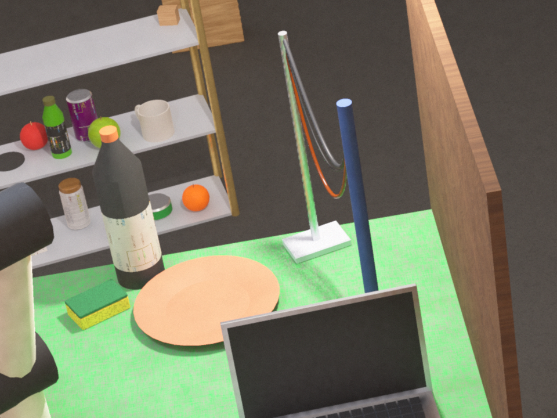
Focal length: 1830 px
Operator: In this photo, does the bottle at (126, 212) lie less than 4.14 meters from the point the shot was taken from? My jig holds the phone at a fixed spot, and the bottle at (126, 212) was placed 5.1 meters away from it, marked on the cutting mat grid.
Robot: No
